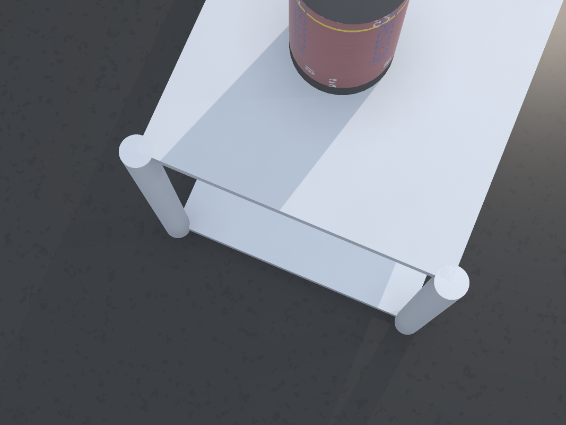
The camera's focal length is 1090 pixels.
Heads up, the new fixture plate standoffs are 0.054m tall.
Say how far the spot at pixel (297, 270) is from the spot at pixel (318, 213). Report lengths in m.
Around 0.25 m.

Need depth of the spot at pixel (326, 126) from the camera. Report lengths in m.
0.686 m from the camera.

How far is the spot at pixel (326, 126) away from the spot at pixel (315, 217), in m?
That's roughly 0.059 m.

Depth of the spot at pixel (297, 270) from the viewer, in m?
Roughly 0.92 m.

